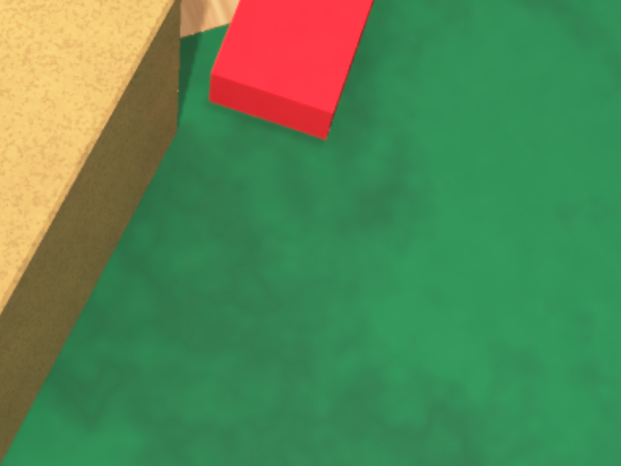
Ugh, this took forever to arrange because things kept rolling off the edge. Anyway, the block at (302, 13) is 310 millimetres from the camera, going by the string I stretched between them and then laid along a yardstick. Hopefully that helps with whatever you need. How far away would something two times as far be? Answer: 620 millimetres.
